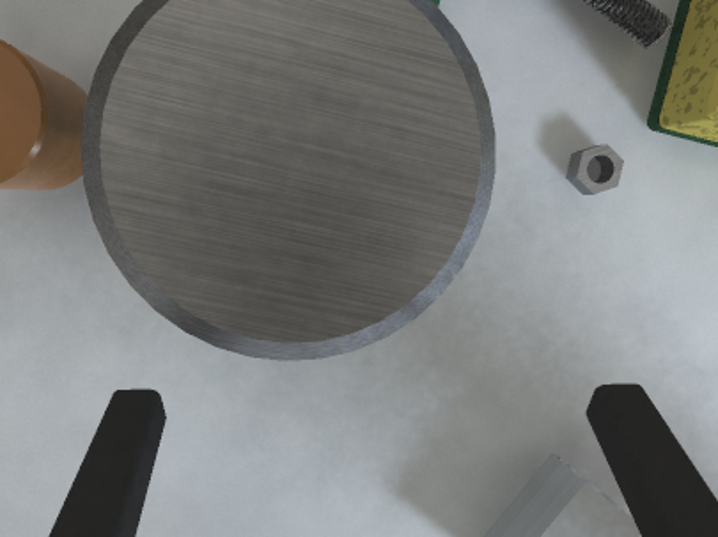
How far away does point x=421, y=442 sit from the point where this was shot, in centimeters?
22.8 cm

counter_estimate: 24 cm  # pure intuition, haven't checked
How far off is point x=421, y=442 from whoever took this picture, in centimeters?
22.8 cm

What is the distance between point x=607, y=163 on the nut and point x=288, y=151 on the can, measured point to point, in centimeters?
16.8 cm

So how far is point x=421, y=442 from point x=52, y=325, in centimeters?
14.3 cm

